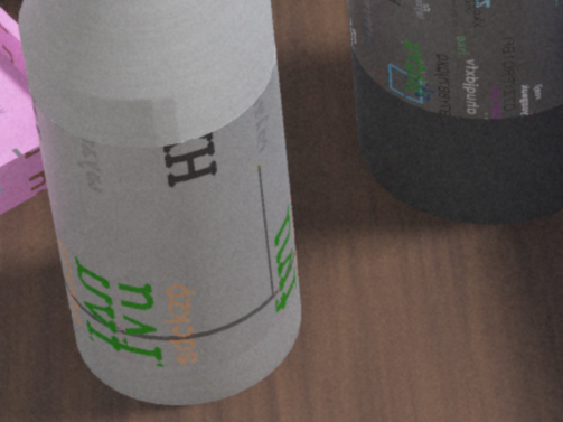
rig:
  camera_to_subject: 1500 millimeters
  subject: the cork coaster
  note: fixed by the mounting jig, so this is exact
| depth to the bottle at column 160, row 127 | 654 millimeters |
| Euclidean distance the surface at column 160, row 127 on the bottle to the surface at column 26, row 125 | 152 millimeters |
